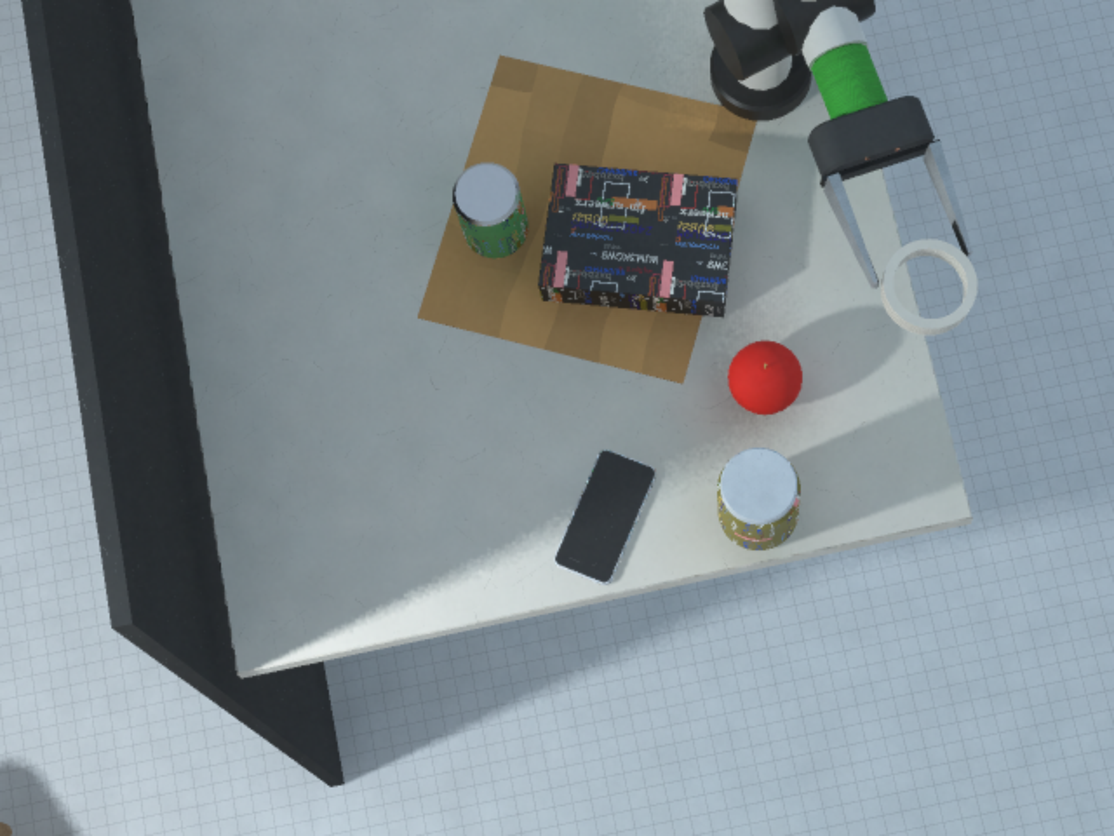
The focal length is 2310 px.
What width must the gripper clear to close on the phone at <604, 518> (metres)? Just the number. 0.07
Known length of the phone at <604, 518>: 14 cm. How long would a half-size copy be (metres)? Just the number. 0.07
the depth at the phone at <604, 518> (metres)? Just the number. 2.51
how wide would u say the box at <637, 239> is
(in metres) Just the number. 0.21
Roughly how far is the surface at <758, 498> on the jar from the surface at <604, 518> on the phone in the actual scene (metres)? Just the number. 0.2
